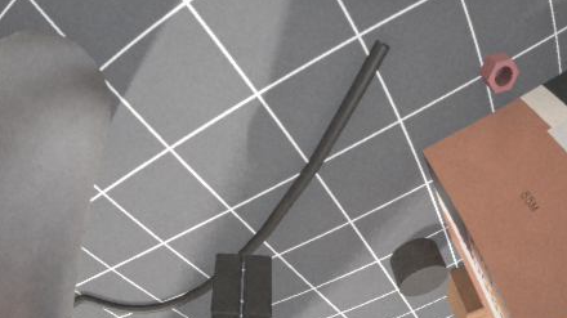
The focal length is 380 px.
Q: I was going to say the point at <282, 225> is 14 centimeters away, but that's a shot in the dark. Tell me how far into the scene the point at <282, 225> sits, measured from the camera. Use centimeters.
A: 16.4 centimeters
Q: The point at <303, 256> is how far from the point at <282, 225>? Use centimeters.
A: 2.6 centimeters
